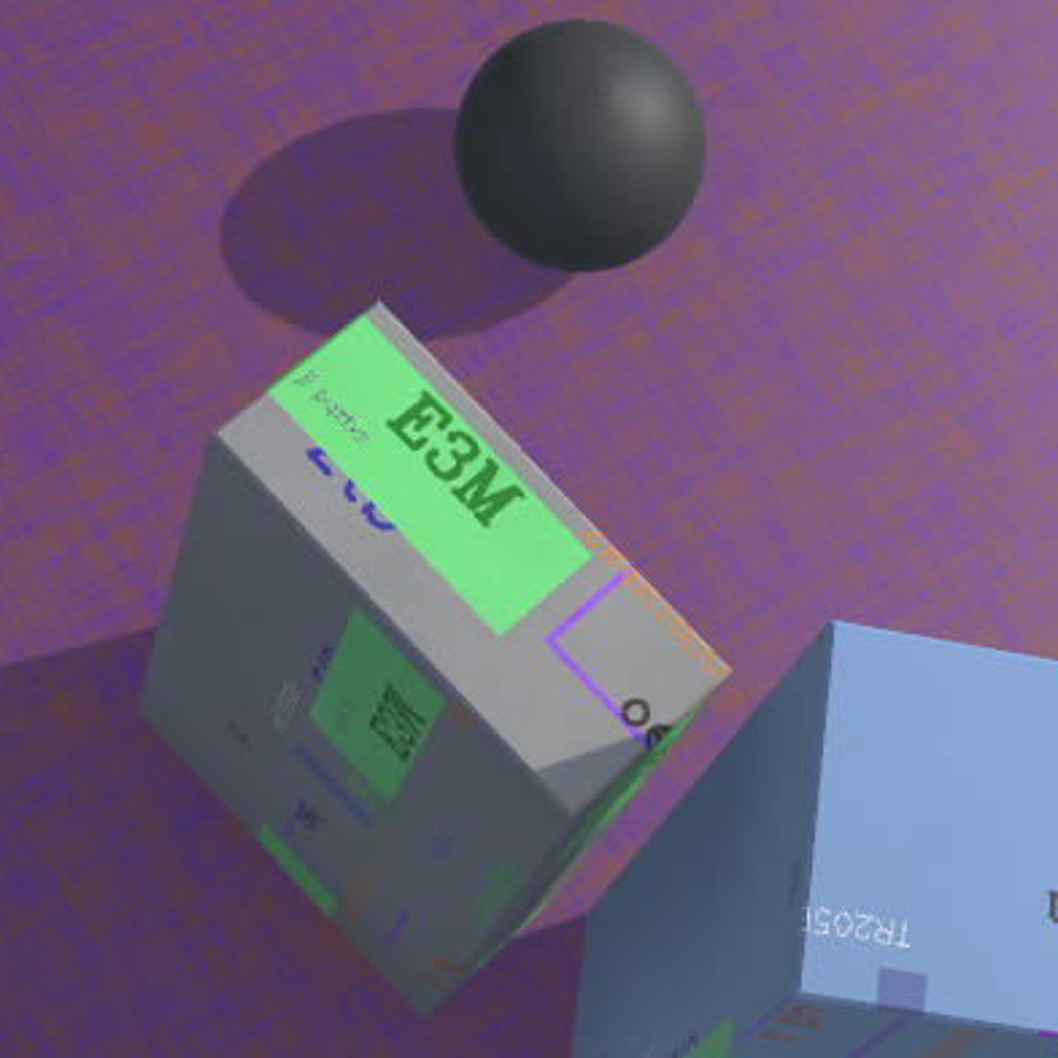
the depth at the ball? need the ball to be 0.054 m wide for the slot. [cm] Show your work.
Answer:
Physical span ~ 5.5 cm
Opposite edges: (454, 145), (705, 145)
Span in pixels = 705 - 454 = 251 px
Focal length ~ 3400 px
Depth = focal length * physical span / span in pixels = 3400 * 5.5 / 251 = 74.5 cm
